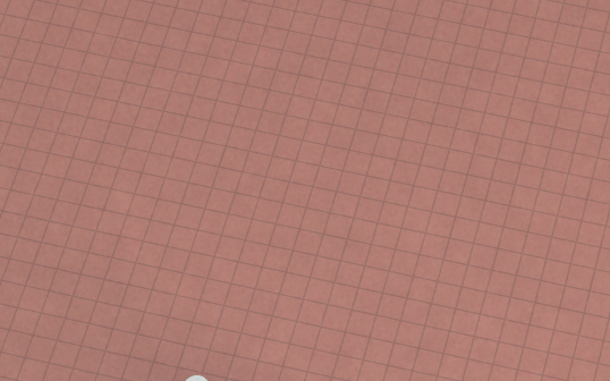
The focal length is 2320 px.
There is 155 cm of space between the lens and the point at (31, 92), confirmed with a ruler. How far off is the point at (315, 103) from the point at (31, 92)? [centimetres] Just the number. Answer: 19
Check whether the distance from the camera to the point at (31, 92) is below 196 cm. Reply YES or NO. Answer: YES
